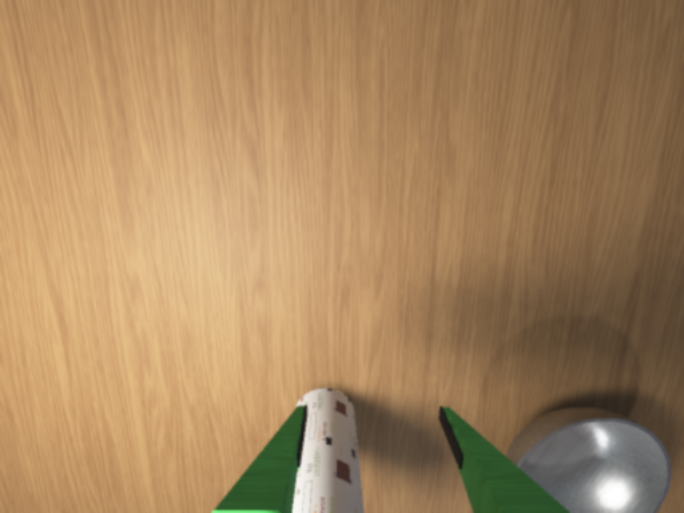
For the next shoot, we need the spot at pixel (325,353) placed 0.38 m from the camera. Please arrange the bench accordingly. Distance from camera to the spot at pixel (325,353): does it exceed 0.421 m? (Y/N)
N
